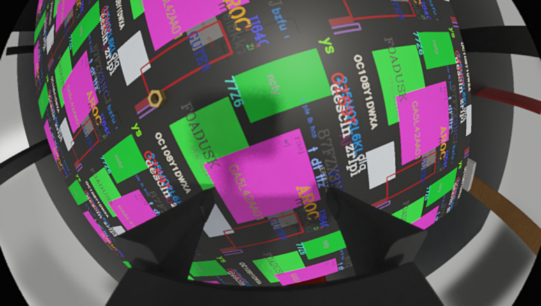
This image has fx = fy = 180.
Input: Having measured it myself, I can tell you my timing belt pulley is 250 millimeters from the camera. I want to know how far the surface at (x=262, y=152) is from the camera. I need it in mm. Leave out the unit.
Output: 135
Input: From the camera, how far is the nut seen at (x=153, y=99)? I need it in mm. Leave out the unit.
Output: 116
